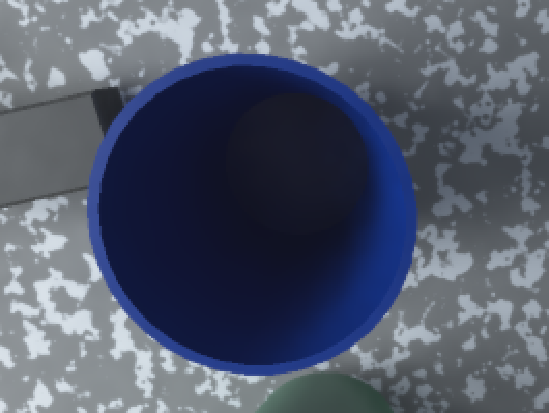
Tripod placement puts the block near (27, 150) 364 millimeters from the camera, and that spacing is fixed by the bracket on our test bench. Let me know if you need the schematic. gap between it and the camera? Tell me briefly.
From what you told me, 364 millimeters.

